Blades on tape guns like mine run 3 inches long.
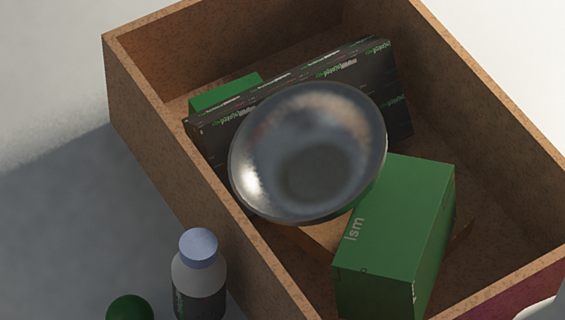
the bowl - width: 5.3 inches
